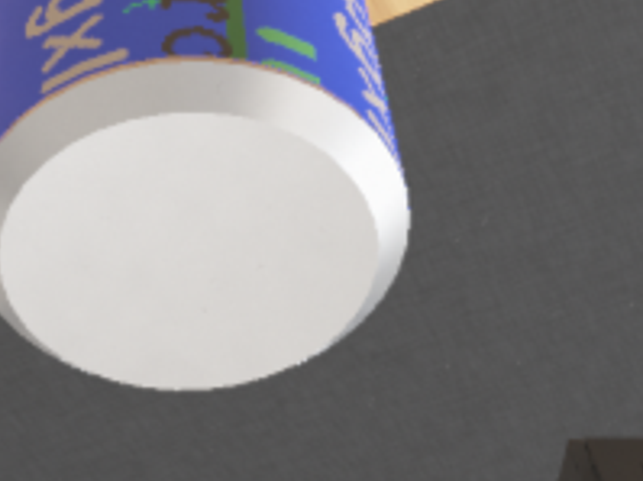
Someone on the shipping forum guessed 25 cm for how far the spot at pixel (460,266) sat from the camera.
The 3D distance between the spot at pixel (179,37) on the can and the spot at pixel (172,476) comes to 134 cm.
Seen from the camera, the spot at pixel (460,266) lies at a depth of 133 cm.
